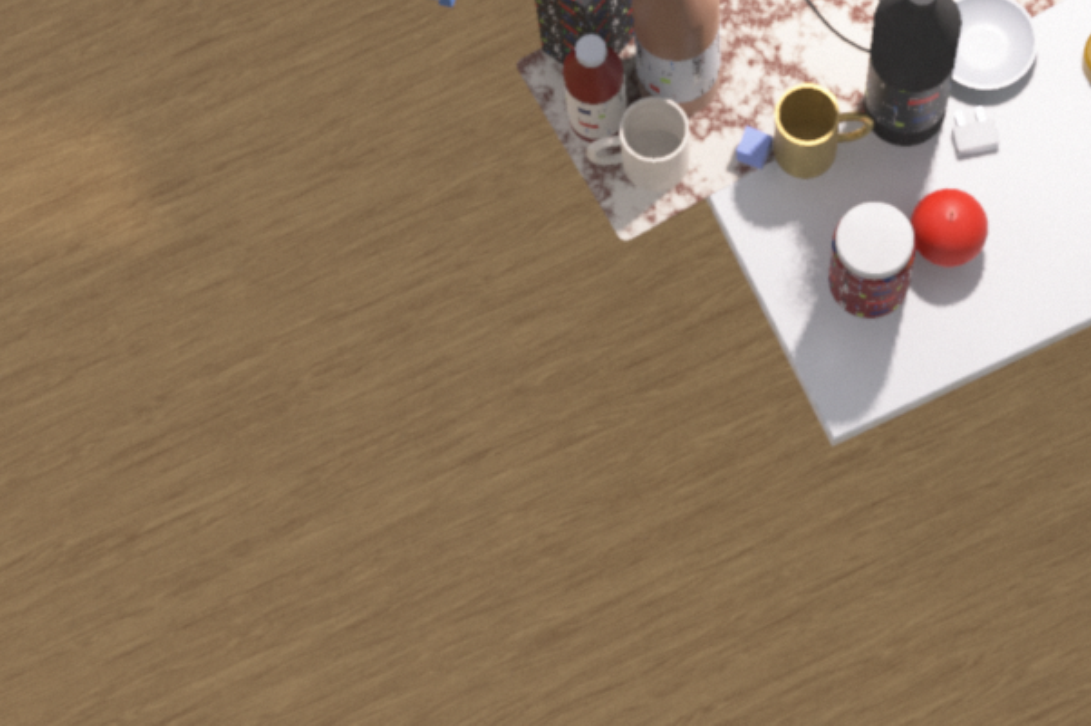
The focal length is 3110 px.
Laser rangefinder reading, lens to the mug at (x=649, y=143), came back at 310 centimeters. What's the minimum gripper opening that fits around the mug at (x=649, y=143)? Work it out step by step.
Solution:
Depth ≈ 310.0 cm (from the question)
Edge pixels: (622, 121), (681, 179)
Span in pixels = √((681 − 622)² + (179 − 121)²) = 83 px
Real span = depth × span in pixels / focal length = 310.0 × 83 / 3110 = 8.3 cm
